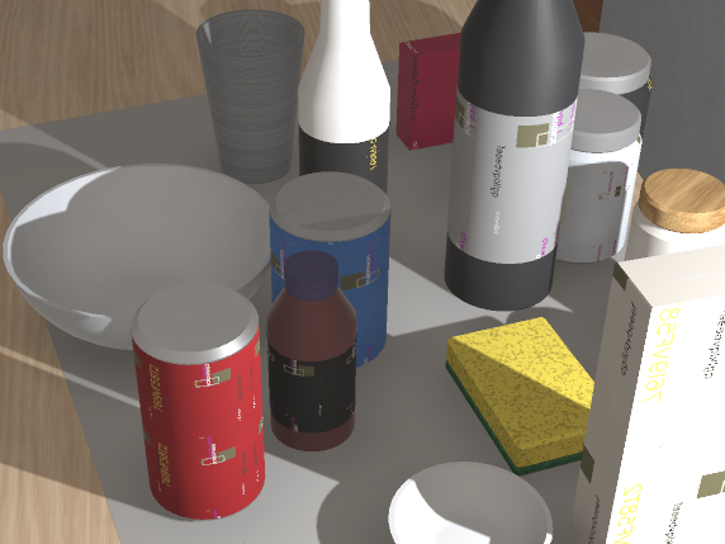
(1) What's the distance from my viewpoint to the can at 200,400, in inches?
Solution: The camera is 25.1 inches from the can at 200,400.
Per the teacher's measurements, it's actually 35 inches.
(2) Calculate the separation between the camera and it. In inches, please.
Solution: Depth: 35 inches.
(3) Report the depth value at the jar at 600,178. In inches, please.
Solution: That's 46.6 inches.
